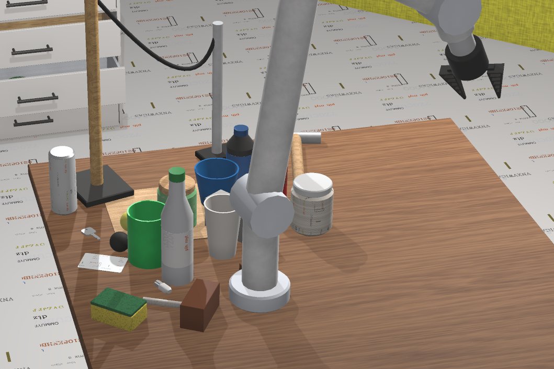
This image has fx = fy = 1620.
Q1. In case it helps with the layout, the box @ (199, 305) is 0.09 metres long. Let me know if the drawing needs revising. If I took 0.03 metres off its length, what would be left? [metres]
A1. Going by the figure you gave, it's 0.06 metres.

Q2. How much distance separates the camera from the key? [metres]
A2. 2.77 metres.

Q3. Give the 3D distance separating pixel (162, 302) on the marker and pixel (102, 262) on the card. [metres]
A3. Straight line: 0.17 metres.

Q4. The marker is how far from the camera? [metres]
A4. The depth is 2.57 metres.

